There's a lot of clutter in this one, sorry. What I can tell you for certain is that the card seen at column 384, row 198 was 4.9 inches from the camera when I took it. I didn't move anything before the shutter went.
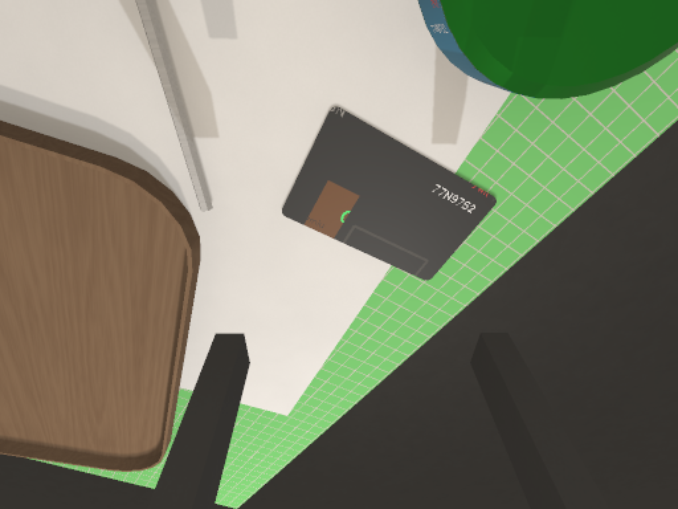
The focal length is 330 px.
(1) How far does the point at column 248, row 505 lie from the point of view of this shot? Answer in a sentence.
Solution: Relative to the camera, the point at column 248, row 505 sits at a depth of 65.7 inches.
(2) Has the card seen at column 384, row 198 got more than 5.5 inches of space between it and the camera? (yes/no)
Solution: no
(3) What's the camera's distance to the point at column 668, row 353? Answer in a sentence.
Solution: The camera is separated from the point at column 668, row 353 by 41.3 inches.
